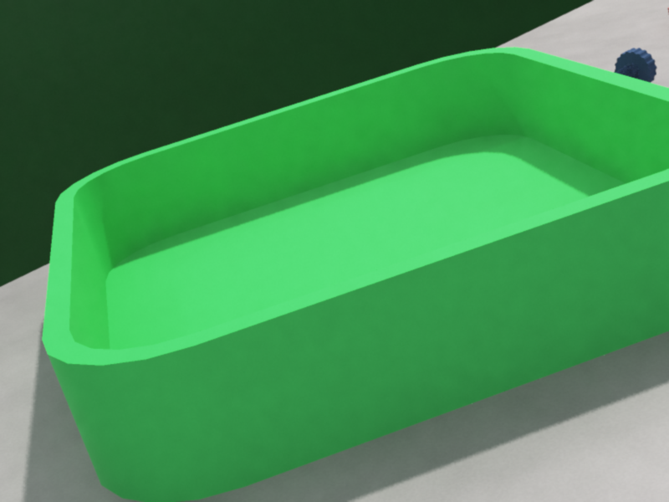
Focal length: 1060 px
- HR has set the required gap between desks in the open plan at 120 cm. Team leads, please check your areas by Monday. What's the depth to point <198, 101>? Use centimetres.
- 81.1 cm
